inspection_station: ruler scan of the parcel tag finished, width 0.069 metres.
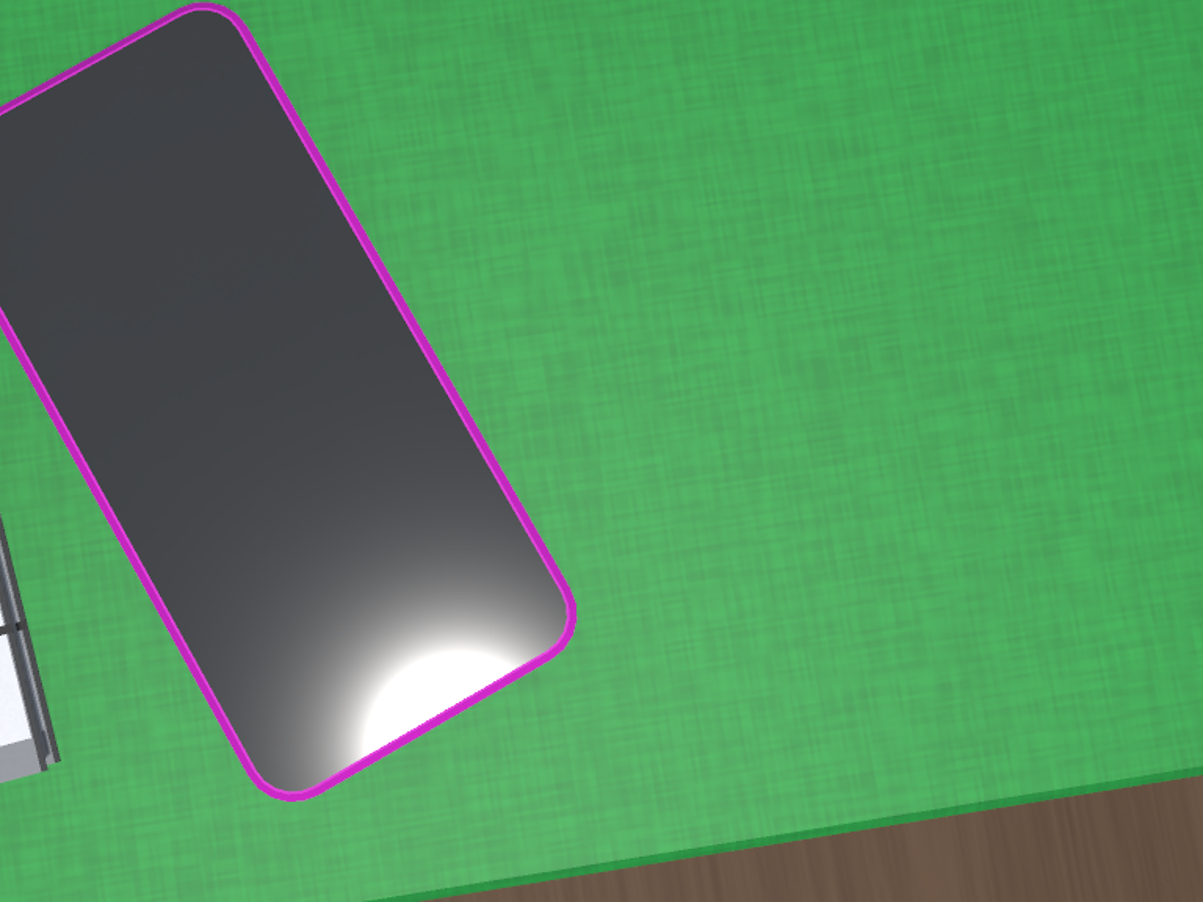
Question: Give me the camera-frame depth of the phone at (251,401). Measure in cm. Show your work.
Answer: Physical span ≈ 6.8 cm
Edges: (90, 489), (409, 311)
Span in the image = √((409 − 90)² + (489 − 311)²) = 365 px
Focal length ≈ 2010 px
Distance from the camera = focal length × physical span ÷ span in the image = 2010 × 6.8 ÷ 365 = 37.4 cm
